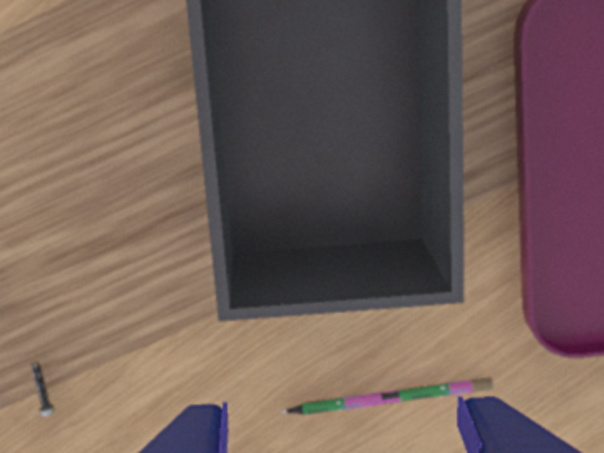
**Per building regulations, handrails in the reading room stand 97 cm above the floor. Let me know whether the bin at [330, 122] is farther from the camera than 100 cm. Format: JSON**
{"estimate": false}

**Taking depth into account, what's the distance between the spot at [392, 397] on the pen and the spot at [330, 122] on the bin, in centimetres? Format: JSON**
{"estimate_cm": 18}

